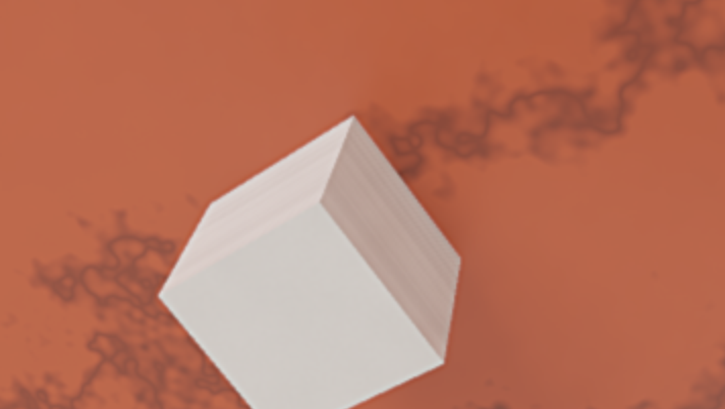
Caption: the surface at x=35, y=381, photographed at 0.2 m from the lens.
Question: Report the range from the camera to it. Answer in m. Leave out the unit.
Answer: 0.2

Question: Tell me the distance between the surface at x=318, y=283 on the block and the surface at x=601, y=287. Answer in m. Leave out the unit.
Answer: 0.047

